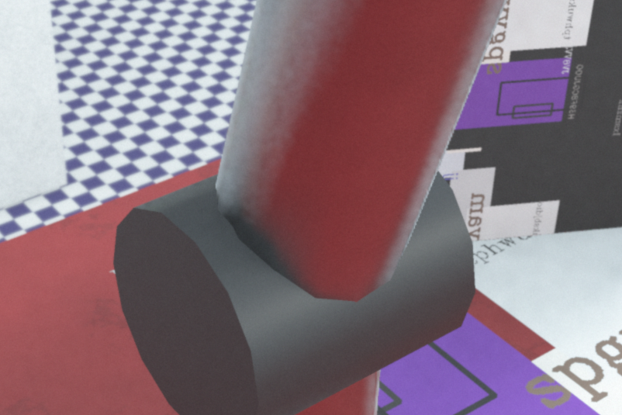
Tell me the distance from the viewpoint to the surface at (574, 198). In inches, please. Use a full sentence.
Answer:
The depth of the surface at (574, 198) is 26.6 in.
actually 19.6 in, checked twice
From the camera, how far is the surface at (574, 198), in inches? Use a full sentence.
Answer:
The distance between the lens and the surface at (574, 198) is 19.6 in.
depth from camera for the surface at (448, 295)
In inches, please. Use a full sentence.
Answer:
The surface at (448, 295) has a depth from the camera of 11 in.
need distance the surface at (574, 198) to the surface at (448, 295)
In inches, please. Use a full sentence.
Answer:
The distance from the surface at (574, 198) to the surface at (448, 295) is 9.1 in.
